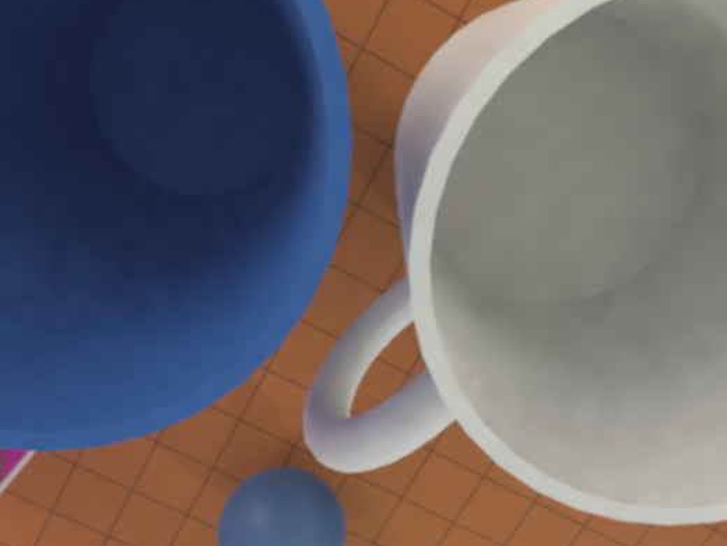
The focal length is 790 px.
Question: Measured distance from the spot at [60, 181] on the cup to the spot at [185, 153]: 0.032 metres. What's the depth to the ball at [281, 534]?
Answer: 0.175 metres

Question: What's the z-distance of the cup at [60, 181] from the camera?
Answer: 0.153 metres

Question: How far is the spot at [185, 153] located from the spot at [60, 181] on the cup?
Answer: 0.032 metres

